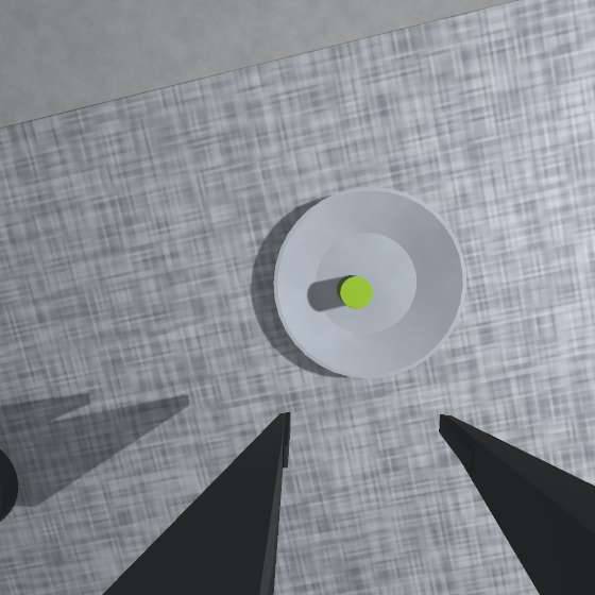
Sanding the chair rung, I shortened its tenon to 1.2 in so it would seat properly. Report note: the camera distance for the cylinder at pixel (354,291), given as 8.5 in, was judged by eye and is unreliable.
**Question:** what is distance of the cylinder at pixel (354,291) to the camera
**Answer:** 10.4 in

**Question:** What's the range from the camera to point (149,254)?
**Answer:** 11.8 in

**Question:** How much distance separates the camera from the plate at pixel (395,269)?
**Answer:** 11.5 in

